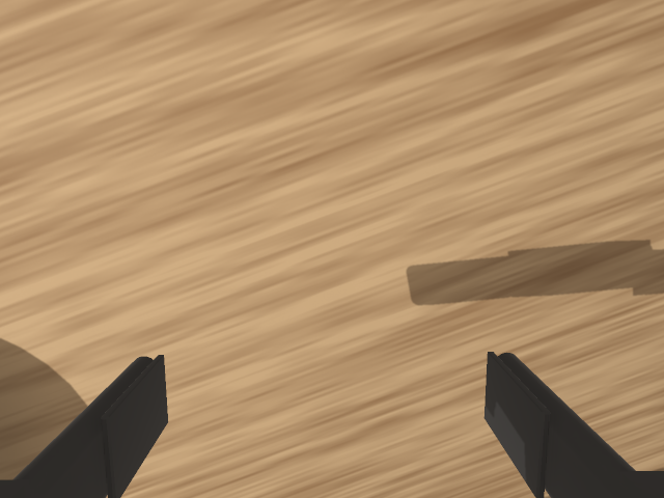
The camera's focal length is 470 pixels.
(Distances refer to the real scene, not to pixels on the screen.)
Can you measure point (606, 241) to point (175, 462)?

approximately 9.1 inches

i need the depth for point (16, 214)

approximately 7.1 inches

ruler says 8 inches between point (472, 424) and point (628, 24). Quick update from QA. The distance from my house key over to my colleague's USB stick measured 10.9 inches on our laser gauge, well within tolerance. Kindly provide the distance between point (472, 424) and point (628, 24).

8 inches

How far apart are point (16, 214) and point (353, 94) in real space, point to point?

approximately 5.6 inches

